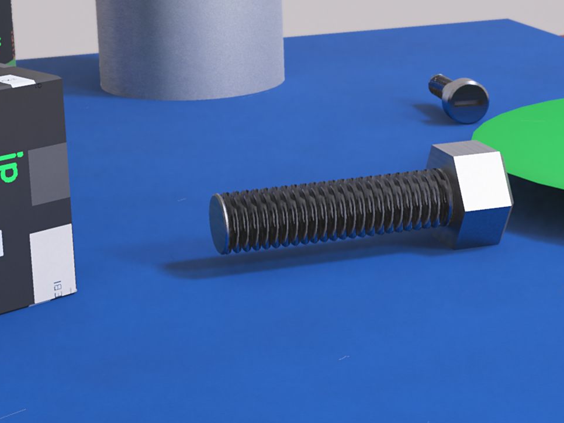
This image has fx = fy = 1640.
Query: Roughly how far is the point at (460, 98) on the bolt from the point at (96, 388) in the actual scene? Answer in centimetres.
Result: 31.3
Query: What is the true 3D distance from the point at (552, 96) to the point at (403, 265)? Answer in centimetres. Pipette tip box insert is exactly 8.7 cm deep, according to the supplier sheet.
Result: 26.1
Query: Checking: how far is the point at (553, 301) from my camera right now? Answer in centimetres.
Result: 48
